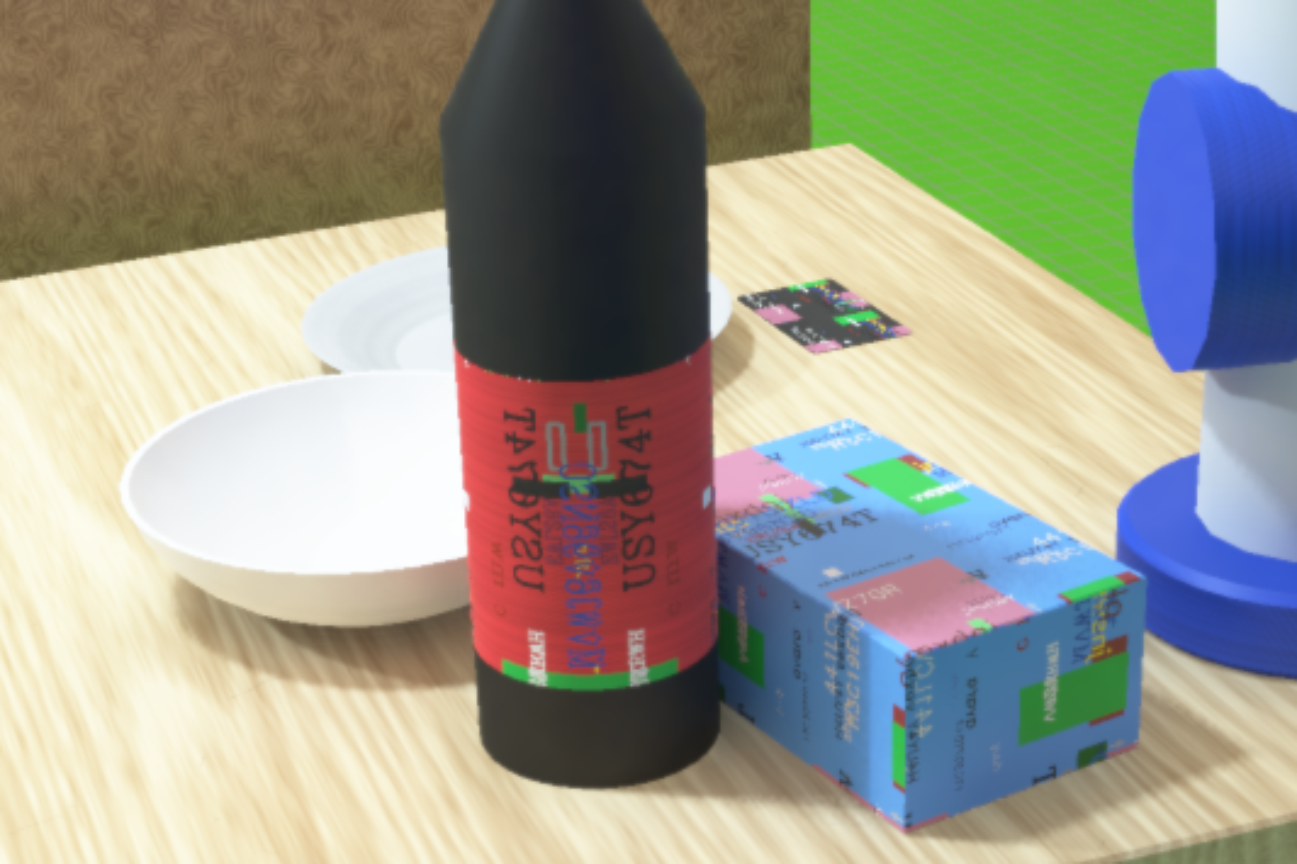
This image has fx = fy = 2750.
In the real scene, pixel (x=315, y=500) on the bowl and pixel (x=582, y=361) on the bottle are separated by 302 mm, point to point.
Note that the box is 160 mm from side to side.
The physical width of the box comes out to 160 mm.
